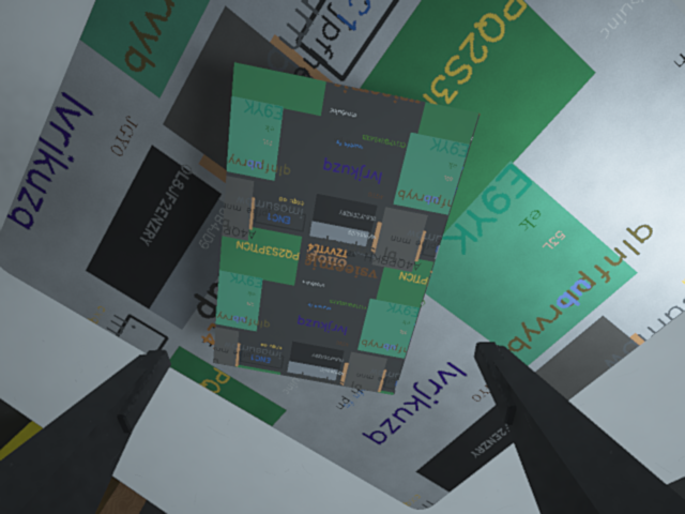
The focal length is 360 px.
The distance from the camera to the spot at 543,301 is 10 in.
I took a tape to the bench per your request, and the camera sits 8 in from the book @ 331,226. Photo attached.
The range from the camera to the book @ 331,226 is 8 in.
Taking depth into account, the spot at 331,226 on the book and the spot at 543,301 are 6 in apart.
